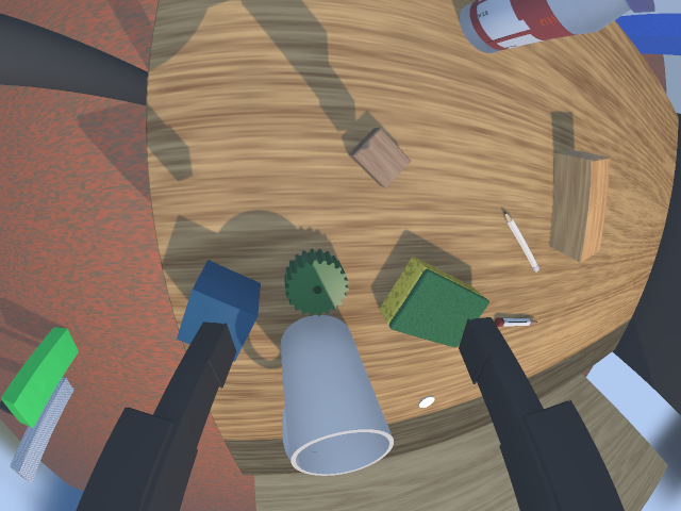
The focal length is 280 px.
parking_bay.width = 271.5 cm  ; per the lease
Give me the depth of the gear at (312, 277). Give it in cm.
19.3 cm

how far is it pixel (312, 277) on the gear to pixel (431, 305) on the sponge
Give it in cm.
10 cm

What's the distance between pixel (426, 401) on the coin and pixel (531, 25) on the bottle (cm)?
41 cm

